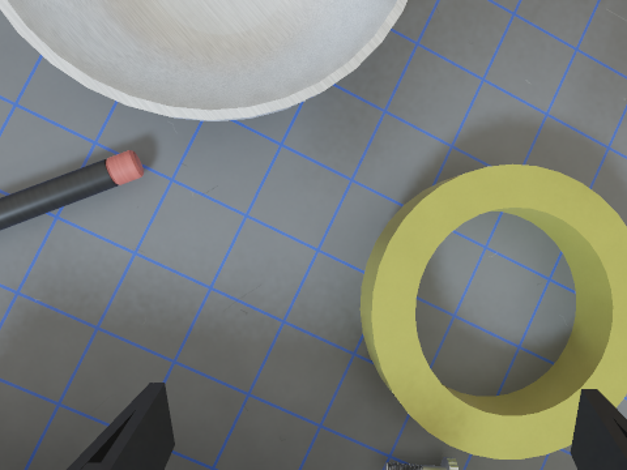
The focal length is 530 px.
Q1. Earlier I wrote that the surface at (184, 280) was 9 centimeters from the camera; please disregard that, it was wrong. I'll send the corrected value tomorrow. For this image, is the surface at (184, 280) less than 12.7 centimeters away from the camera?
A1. No

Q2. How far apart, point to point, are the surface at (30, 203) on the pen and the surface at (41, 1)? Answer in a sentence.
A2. They're about 6.6 centimeters apart.

